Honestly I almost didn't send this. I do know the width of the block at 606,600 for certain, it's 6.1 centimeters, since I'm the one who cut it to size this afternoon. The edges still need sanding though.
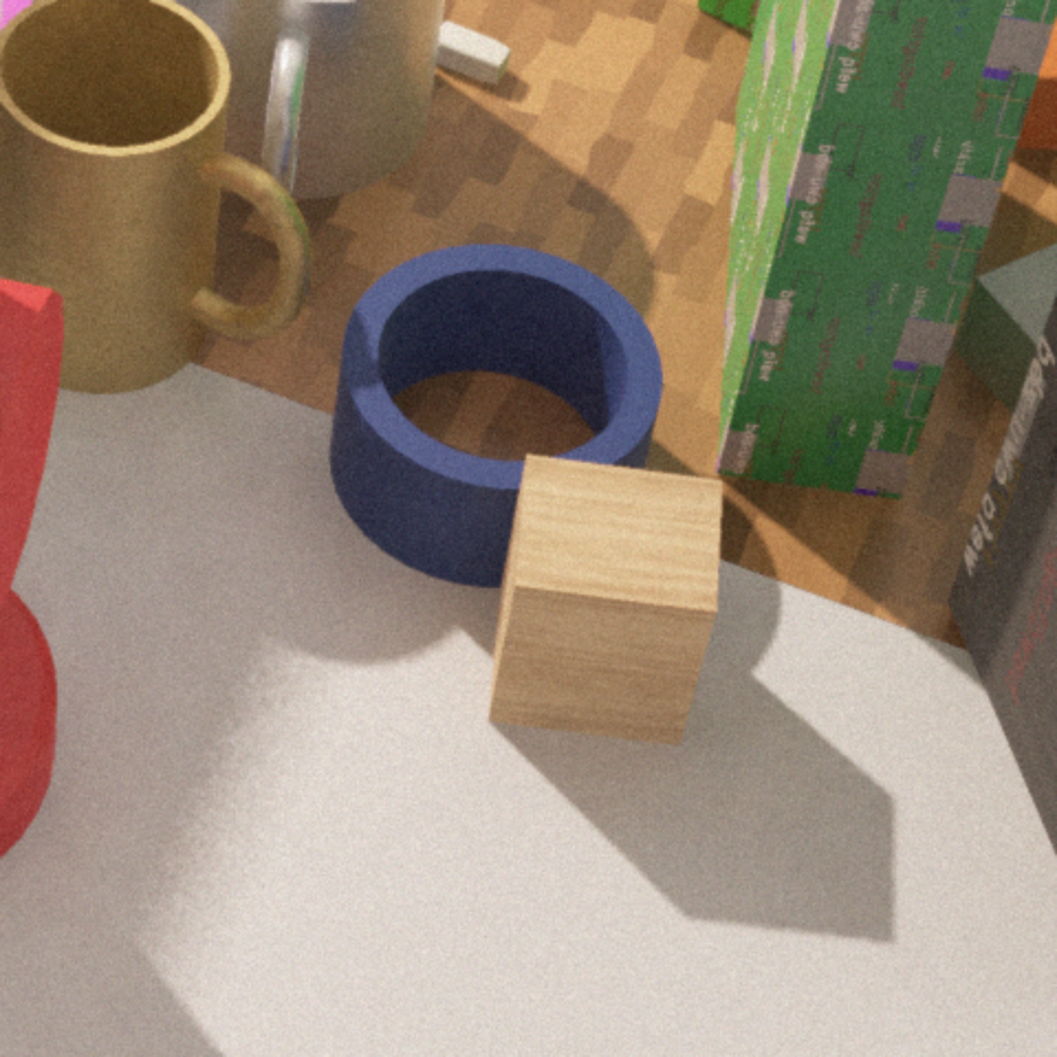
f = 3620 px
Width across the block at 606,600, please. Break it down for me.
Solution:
Physical size ≈ 6.1 cm (given)
There's nothing to calculate: the width is 6.1 cm.
